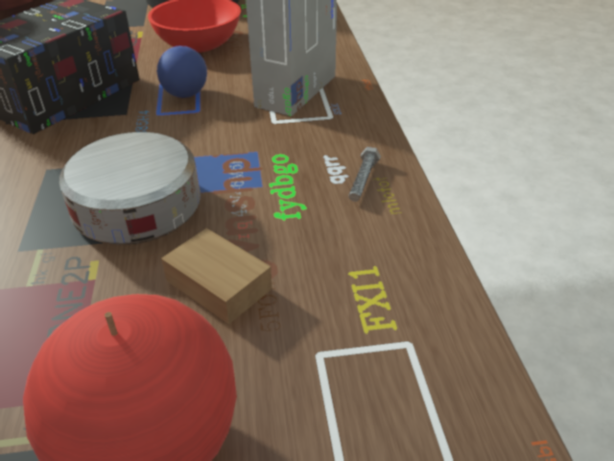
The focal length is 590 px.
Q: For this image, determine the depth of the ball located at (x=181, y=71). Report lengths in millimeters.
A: around 491 millimeters
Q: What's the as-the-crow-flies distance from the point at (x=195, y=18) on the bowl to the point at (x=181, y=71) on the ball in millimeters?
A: around 165 millimeters
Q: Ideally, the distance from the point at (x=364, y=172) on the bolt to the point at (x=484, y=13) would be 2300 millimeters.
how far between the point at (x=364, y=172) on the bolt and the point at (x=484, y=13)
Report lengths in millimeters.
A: around 2516 millimeters
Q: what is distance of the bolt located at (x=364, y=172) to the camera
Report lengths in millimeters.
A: around 412 millimeters
